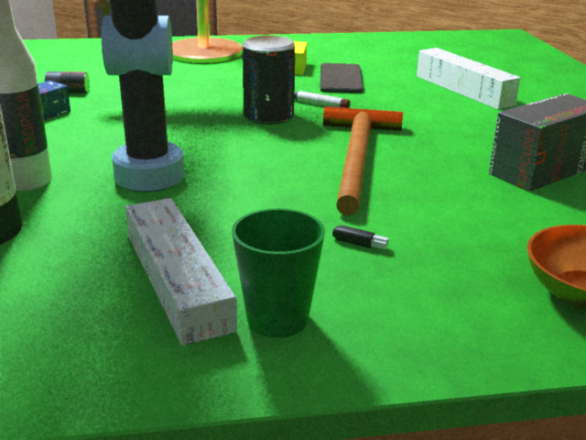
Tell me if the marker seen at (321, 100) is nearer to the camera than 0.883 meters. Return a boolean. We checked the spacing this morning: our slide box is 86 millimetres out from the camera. False
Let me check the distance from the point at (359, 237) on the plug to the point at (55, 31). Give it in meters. About 4.049 meters
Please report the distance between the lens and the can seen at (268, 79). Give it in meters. About 0.987 meters
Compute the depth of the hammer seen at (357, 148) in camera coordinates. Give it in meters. About 0.885 meters
